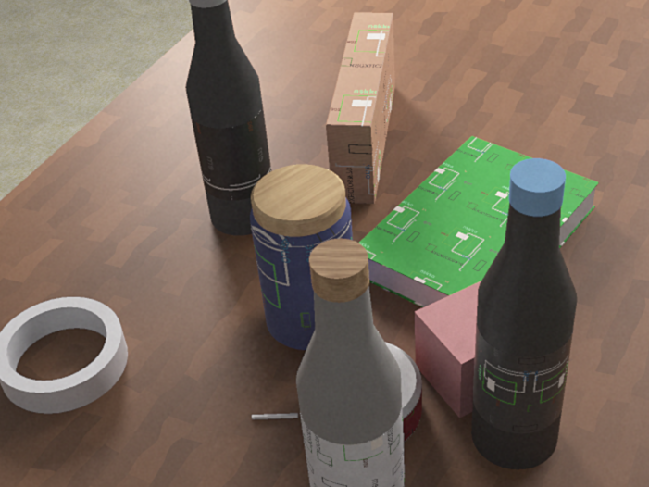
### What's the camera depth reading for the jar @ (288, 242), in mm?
Depth: 701 millimetres.

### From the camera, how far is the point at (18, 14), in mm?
Around 2748 millimetres.

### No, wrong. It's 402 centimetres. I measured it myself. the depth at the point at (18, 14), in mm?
4020 millimetres.

